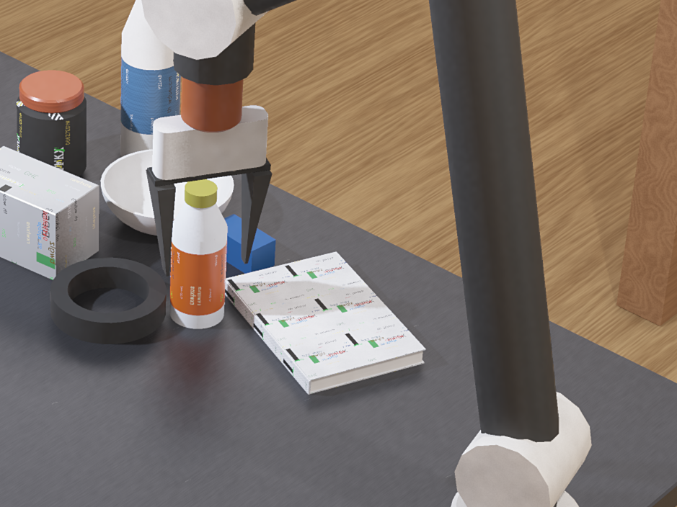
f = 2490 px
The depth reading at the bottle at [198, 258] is 2.26m.
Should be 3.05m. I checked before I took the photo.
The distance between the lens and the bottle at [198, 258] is 3.05m.
